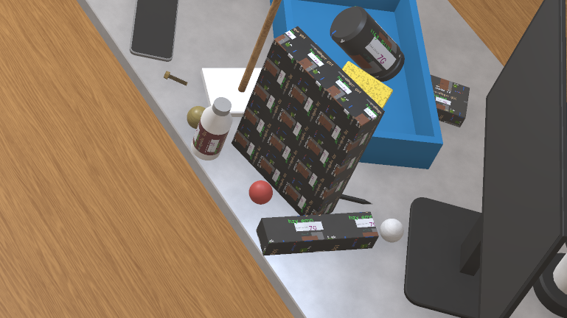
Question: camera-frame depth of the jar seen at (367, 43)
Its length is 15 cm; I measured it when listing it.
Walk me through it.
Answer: Actual size ≈ 15.0 cm, as given
Edges: (338, 14), (396, 74)
Apparent size = √((396 - 338)² + (74 - 14)²) = 83 px
Focal length ≈ 1520 px
Depth = focal length × actual size / apparent size = 1520 × 15.0 / 83 = 274.7 cm
